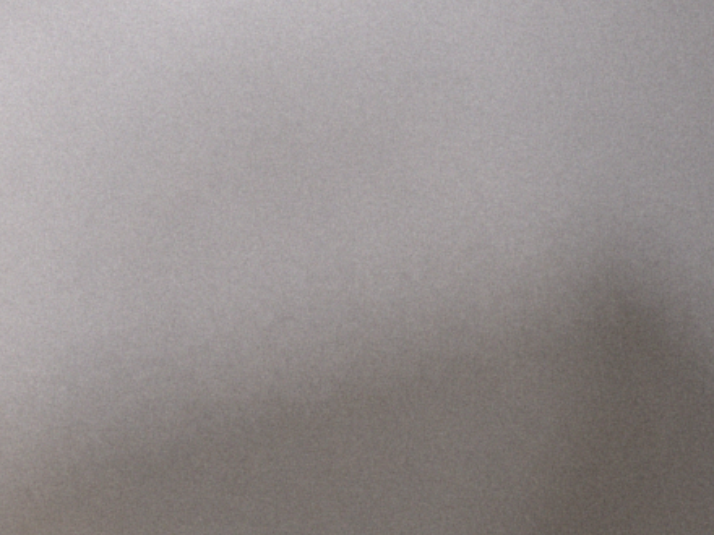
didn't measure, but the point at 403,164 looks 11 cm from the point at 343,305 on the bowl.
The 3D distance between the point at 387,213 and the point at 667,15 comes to 4.9 cm.
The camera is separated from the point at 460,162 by 39.9 cm.
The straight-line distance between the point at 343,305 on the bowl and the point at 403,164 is 2.4 cm.
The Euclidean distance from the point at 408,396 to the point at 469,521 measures 2 cm.
